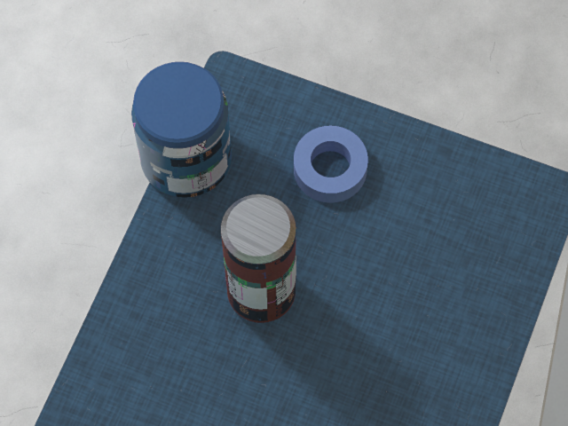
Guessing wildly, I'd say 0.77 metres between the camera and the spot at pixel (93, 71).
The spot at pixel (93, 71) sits 1.384 metres from the camera.
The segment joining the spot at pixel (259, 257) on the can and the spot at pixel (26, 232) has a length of 0.242 metres.
